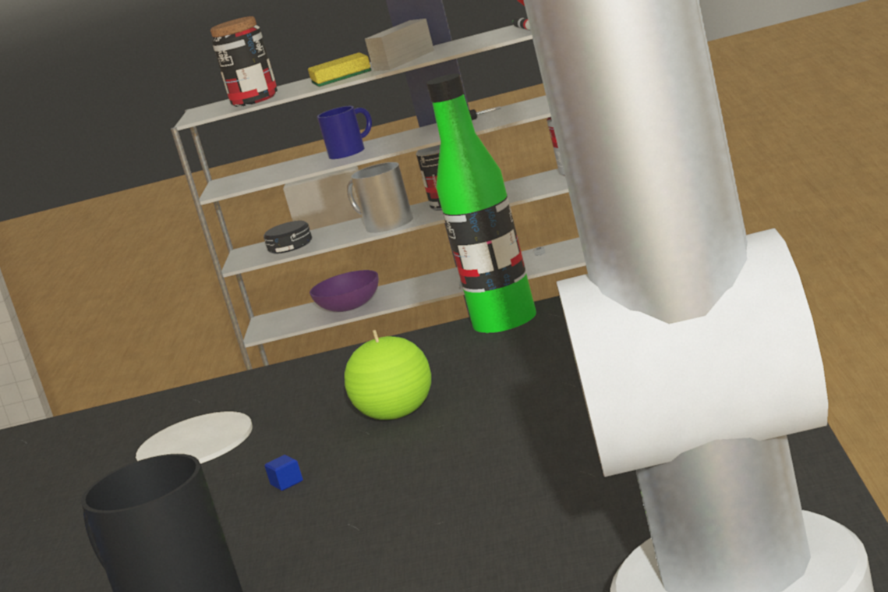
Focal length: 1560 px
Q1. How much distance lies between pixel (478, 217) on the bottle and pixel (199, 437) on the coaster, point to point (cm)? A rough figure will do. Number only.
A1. 31

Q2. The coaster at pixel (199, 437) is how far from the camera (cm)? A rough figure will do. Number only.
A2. 135

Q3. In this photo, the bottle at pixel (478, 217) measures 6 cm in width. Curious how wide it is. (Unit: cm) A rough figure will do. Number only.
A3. 6

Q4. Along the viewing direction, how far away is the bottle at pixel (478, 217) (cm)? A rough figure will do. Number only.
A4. 141

